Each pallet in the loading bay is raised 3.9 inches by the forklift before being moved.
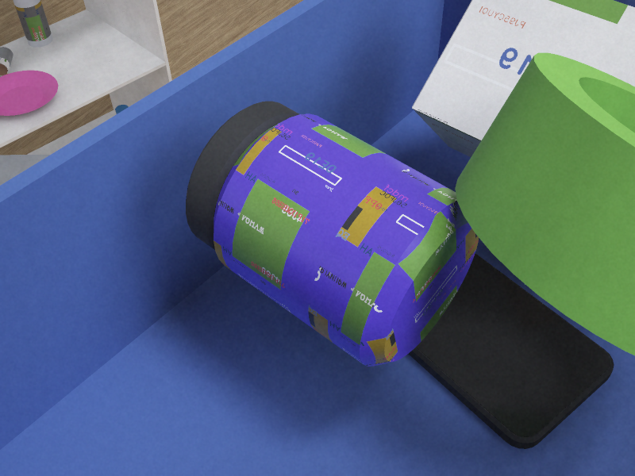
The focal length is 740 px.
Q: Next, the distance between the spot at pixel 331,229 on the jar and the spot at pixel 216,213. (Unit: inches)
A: 1.9
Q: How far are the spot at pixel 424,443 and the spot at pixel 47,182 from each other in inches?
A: 7.5
